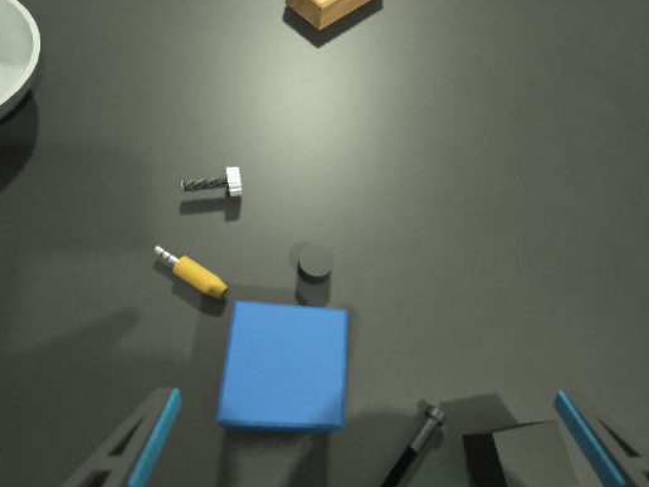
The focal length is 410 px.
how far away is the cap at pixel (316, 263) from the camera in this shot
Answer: ~19.3 centimetres.
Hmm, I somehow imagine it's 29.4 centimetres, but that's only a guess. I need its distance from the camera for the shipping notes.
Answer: ~19.3 centimetres.
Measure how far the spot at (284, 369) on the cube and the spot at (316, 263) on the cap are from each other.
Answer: ~6.4 centimetres.
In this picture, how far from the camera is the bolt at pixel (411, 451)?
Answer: ~16.5 centimetres.
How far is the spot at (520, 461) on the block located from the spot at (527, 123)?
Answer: ~21.3 centimetres.
